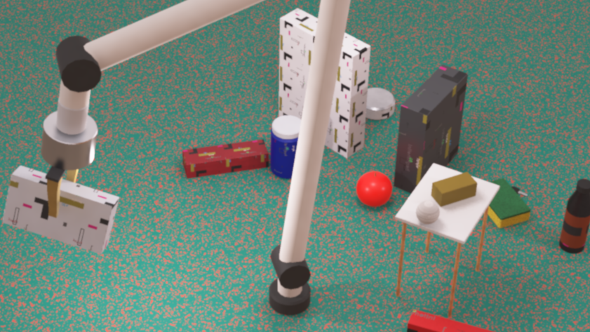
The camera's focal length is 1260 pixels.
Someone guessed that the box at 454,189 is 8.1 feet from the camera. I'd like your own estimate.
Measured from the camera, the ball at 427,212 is 7.3 feet away.
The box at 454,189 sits 7.5 feet from the camera.
